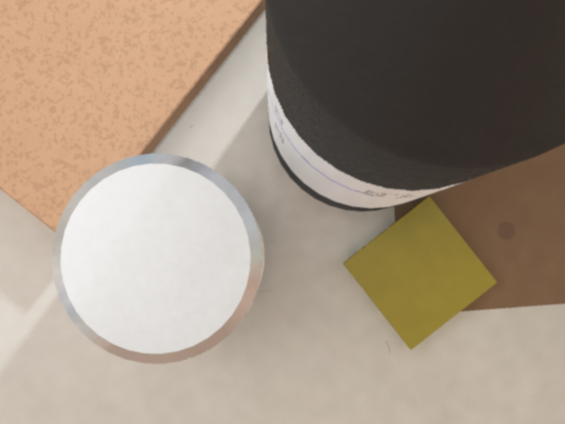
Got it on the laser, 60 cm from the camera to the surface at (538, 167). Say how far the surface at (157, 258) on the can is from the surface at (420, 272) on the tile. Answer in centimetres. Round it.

21

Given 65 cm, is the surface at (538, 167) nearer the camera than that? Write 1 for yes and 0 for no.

1

